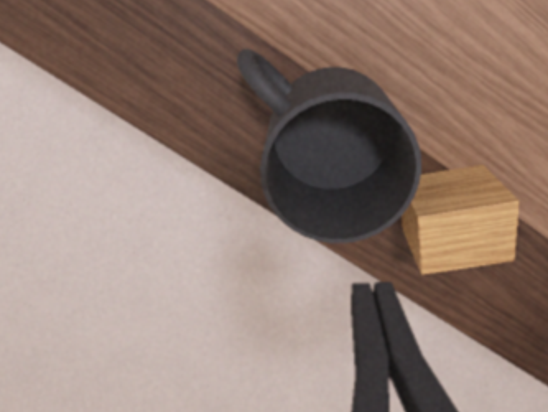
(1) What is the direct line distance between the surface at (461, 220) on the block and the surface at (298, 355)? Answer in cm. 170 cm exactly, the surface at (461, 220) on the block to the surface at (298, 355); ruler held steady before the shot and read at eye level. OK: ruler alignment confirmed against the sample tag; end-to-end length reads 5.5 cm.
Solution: 170 cm
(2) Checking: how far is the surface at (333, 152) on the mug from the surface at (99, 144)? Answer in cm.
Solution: approximately 127.8 cm
